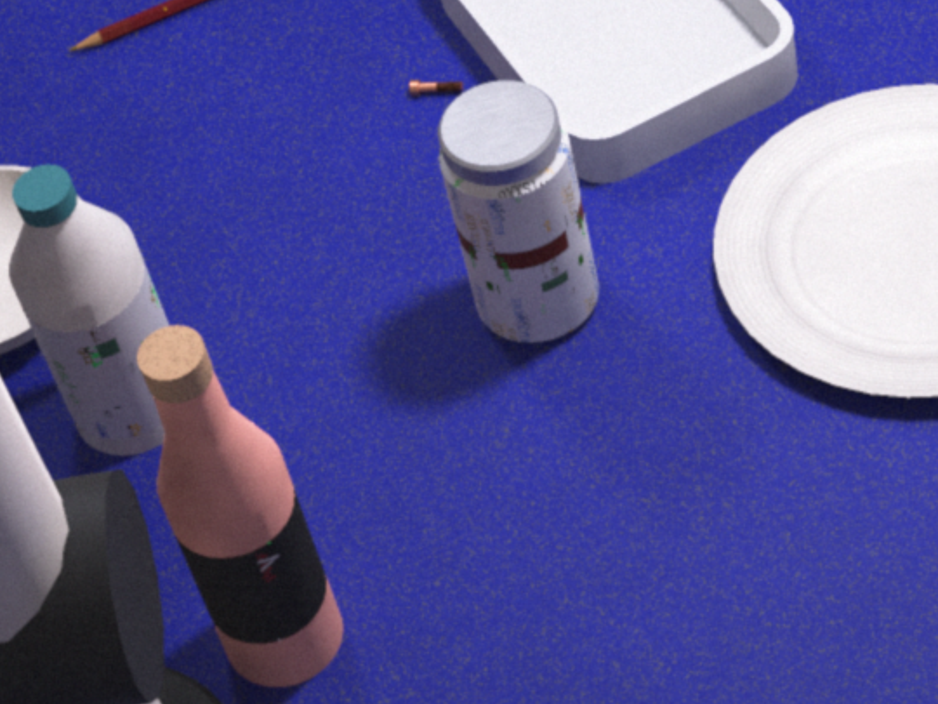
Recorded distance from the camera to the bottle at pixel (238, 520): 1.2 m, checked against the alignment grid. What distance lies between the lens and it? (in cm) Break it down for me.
Distance from the camera = 120.0 cm (your figure)
There's nothing to calculate: the depth is 120.0 cm.
